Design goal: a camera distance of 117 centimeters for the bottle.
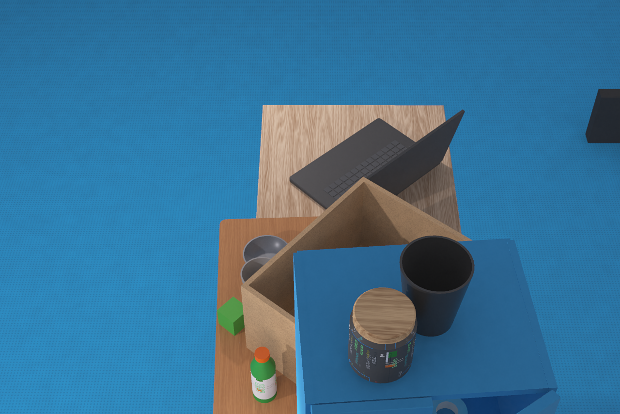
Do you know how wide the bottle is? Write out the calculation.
Depth ≈ 186.7 cm
Endpoints: (251, 375), (275, 374)
Apparent size = √((275 - 251)² + (375 - 374)²) = 24 px
Focal length ≈ 930 px
True size = depth × apparent size / focal length = 186.7 × 24 / 930 = 4.8 cm
